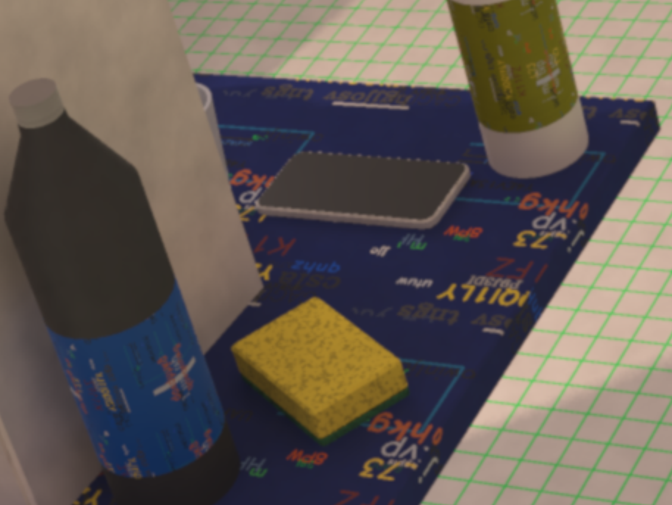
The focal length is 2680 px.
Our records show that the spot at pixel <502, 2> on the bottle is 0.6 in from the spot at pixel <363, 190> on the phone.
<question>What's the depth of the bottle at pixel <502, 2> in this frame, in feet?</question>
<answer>6.2 ft</answer>
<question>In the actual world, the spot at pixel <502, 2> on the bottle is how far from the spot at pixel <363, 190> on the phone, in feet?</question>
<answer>That 0.6 in doesn't fit this picture. I'd estimate 0.6 ft.</answer>
